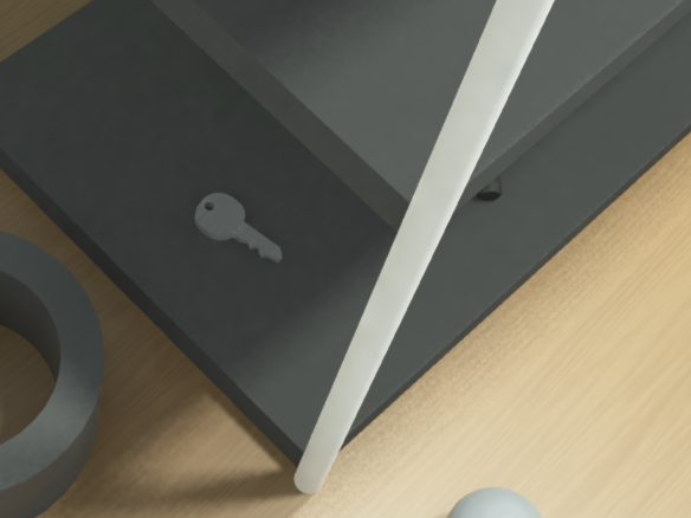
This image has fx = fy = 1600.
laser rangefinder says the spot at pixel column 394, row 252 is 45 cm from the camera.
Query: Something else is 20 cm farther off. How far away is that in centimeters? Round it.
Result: 65
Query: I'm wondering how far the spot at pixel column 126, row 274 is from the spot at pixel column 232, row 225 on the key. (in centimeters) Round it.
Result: 5
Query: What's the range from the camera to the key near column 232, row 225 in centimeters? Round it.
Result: 64
